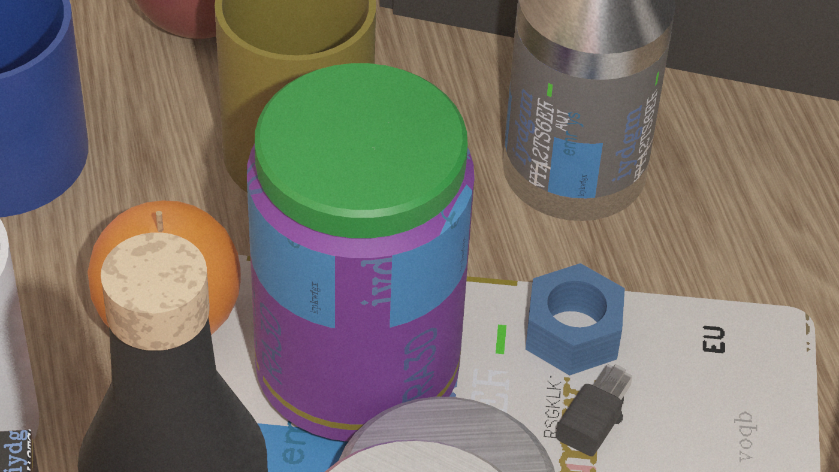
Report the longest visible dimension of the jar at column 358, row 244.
146 mm
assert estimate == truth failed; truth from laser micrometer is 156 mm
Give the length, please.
156 mm
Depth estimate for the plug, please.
890 mm
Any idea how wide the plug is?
20 mm
